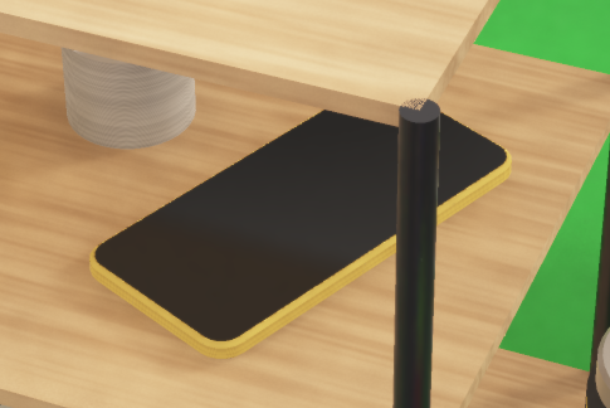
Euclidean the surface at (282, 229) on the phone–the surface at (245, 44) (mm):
184
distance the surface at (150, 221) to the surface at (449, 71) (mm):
215
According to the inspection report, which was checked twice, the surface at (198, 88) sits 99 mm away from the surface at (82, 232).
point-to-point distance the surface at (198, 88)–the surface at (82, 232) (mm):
99
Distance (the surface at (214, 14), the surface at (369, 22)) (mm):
47
